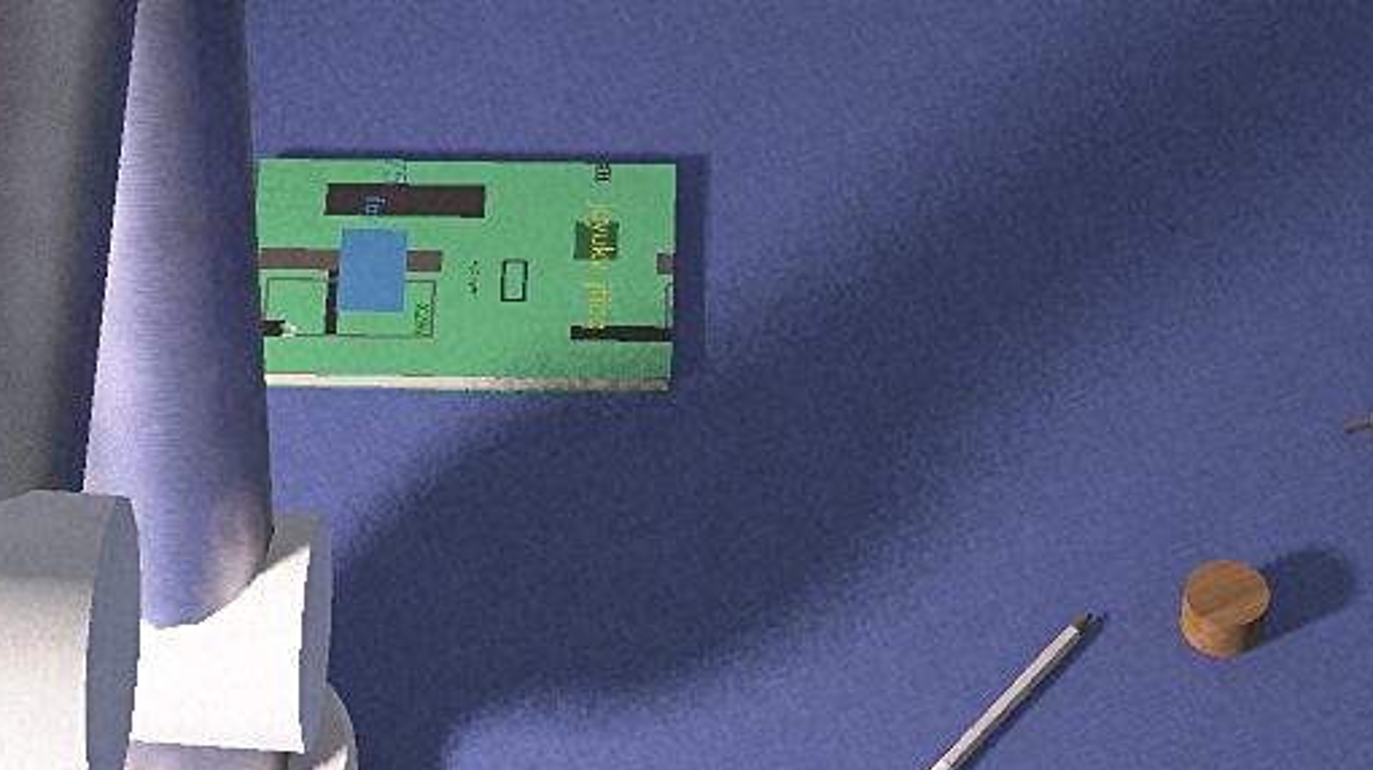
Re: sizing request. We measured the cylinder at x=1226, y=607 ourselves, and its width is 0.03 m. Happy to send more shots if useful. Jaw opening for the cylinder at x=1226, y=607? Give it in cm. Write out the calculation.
Real size = 3.0 cm (your figure)
There's nothing to calculate: the width is 3.0 cm.
